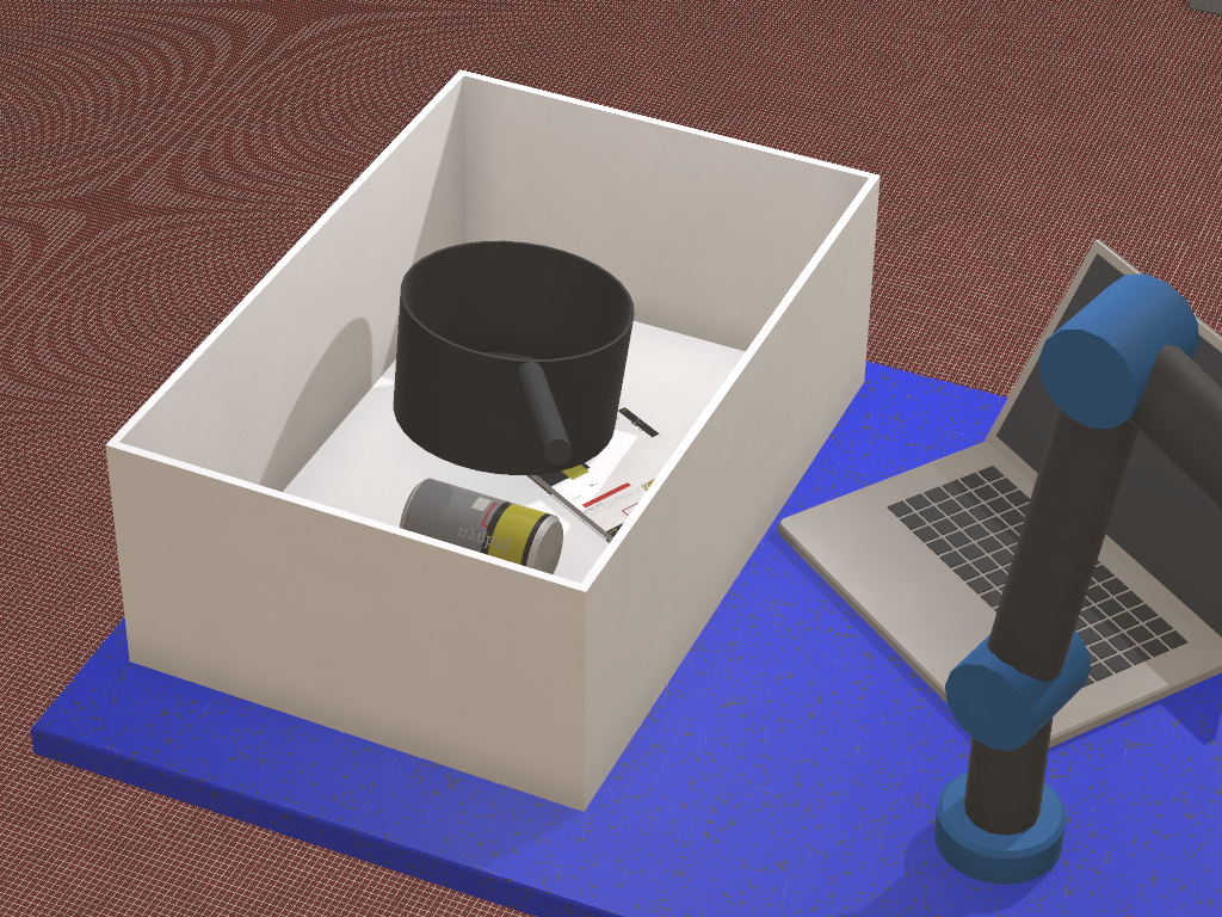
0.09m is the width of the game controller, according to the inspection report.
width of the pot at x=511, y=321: 0.19m
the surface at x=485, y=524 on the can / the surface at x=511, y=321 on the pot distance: 0.3m
